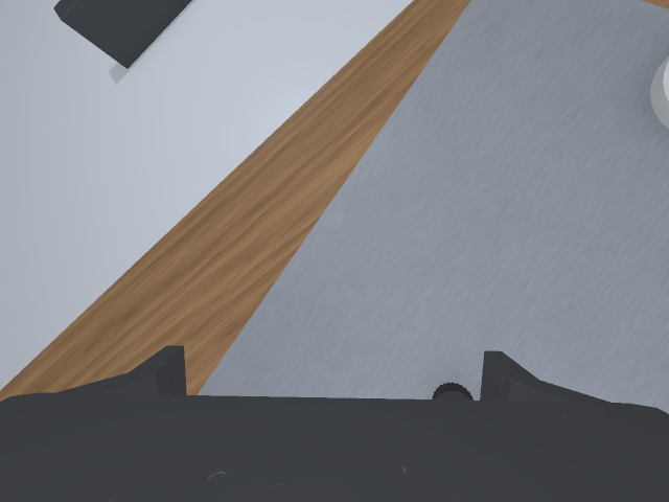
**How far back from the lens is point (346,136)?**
Seen from the camera, point (346,136) lies at a depth of 352 mm.

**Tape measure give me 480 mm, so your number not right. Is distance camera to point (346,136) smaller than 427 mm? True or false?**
False

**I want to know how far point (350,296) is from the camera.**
Along the camera's viewing axis, point (350,296) is 448 mm out.

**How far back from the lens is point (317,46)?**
Point (317,46) is at a depth of 1596 mm.

